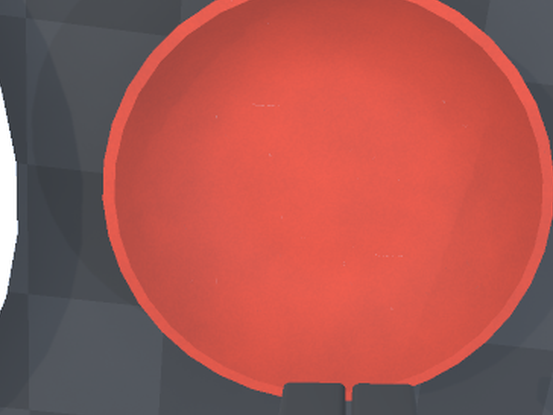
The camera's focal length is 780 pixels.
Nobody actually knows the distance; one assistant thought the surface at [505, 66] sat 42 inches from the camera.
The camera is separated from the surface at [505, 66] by 7 inches.
